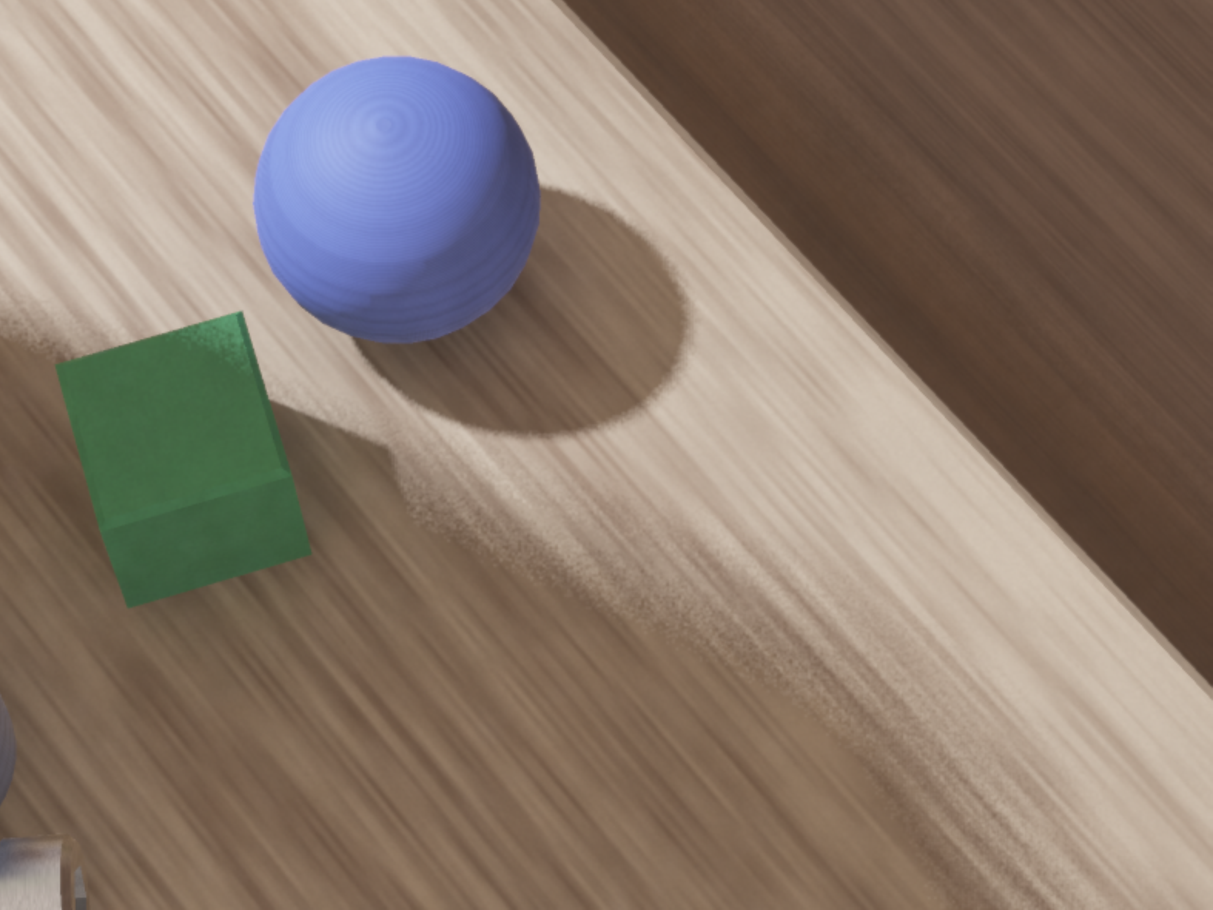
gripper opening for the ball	39 mm
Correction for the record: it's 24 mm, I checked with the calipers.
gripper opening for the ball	24 mm
